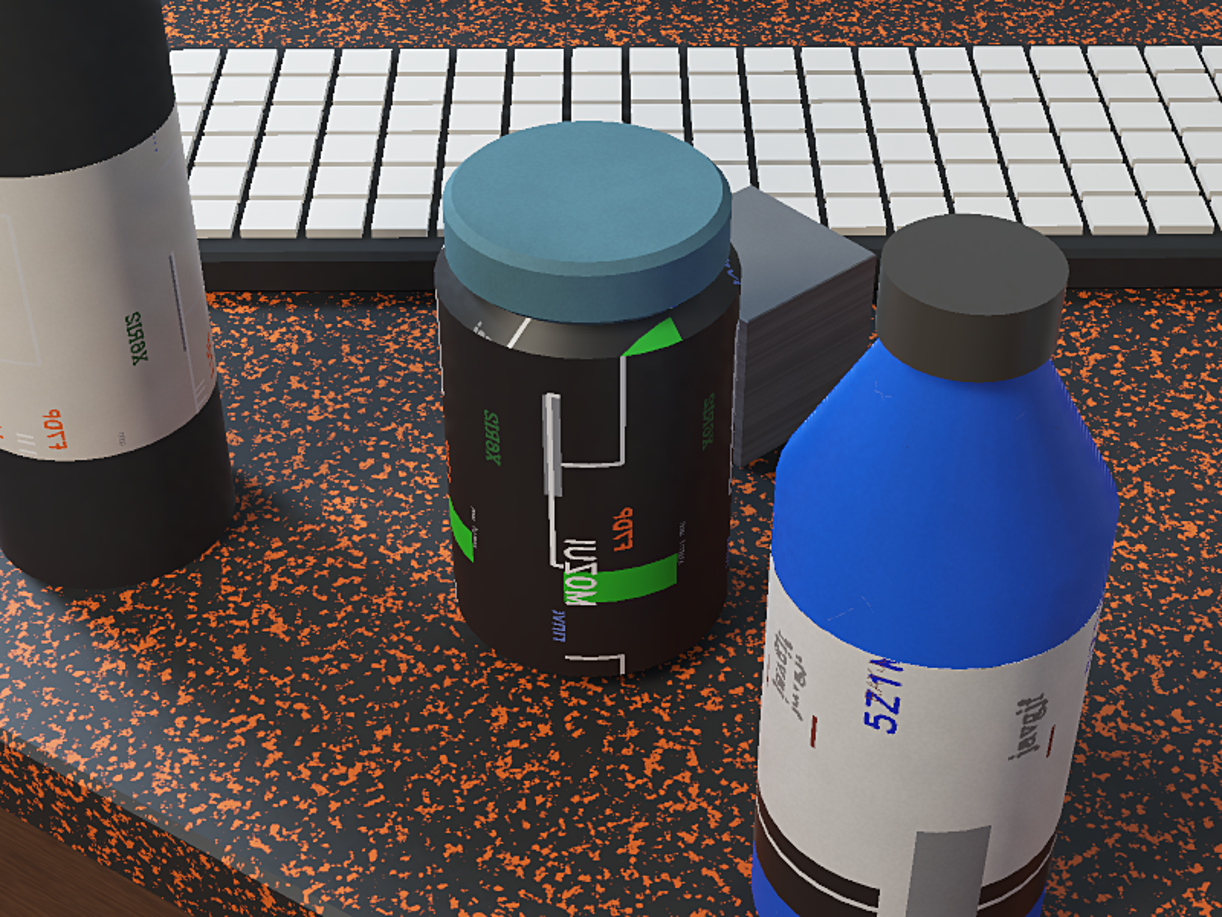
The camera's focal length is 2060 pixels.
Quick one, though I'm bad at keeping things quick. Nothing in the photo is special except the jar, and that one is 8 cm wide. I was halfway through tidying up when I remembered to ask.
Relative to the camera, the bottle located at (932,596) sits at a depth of 43 cm.
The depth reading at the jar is 53 cm.
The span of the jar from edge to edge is 8 cm.
